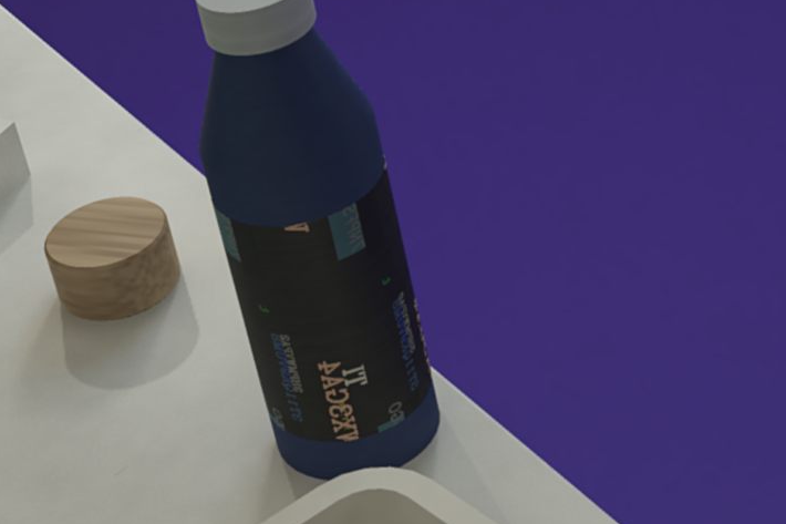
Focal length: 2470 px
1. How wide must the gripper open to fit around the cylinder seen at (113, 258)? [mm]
41 mm
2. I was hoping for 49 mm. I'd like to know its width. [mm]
41 mm
